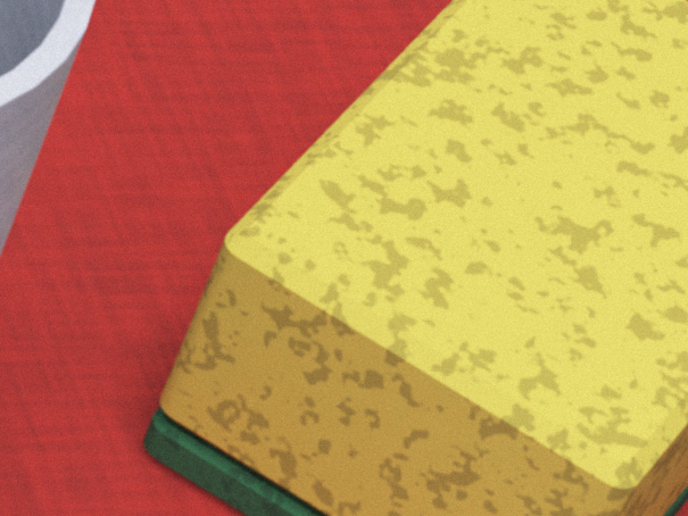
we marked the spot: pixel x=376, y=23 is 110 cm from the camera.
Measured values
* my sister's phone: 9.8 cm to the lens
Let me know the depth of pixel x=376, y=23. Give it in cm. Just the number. 110
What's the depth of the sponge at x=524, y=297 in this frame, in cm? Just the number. 98.4
